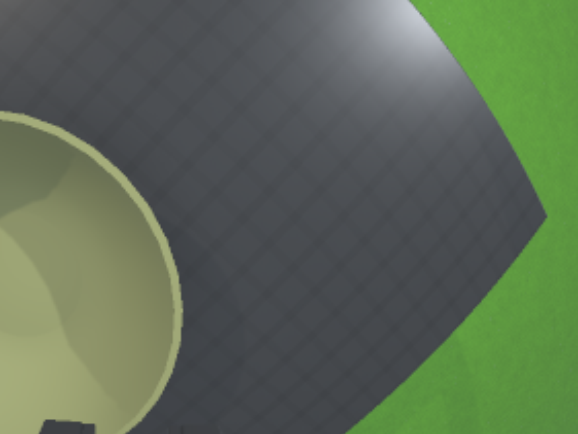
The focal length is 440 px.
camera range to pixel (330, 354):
0.233 metres
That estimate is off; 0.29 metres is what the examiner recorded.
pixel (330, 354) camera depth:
0.29 metres
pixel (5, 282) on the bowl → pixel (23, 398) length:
0.074 metres
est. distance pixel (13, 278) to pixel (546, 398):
2.53 metres
